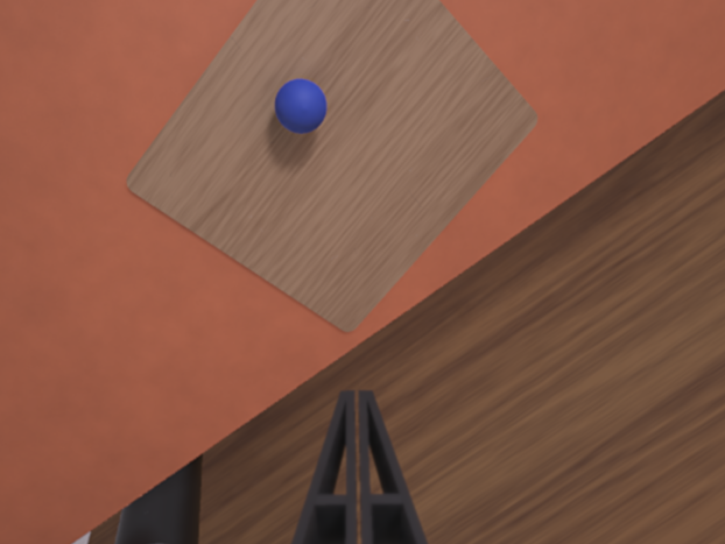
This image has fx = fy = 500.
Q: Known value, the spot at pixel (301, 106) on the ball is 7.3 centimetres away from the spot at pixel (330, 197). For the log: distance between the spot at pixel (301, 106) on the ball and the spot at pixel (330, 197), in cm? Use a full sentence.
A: Measured in 3D, the distance from the spot at pixel (301, 106) on the ball to the spot at pixel (330, 197) is 7.3 centimetres.
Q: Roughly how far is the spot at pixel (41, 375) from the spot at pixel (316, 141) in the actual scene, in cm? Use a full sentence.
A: In the real scene, the spot at pixel (41, 375) and the spot at pixel (316, 141) are separated by 24.7 centimetres, point to point.
